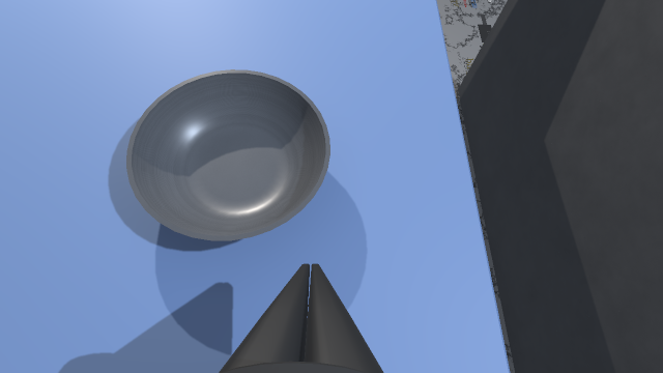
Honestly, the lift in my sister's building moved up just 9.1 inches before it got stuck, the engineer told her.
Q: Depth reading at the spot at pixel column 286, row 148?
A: 10.6 inches
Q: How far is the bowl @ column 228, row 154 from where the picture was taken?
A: 10.5 inches
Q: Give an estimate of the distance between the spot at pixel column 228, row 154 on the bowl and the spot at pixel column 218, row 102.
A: 1.6 inches
